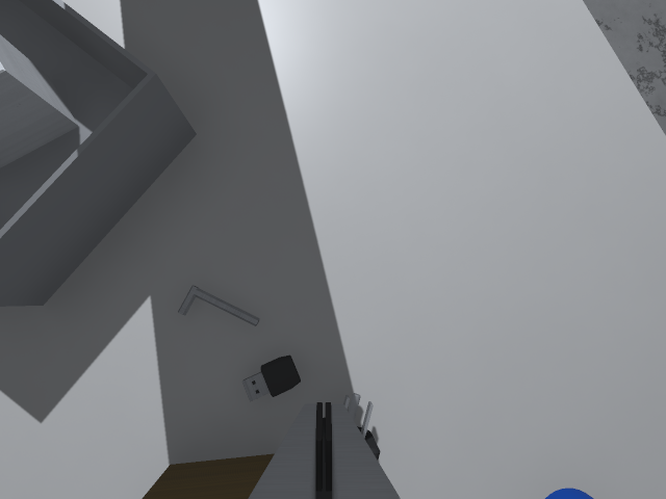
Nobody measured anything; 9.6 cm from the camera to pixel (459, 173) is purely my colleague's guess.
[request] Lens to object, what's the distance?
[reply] 24.4 cm
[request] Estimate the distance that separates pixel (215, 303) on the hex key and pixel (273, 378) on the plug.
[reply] 5.3 cm
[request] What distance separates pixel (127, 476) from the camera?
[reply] 20.9 cm
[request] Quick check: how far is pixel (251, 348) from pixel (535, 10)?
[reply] 29 cm
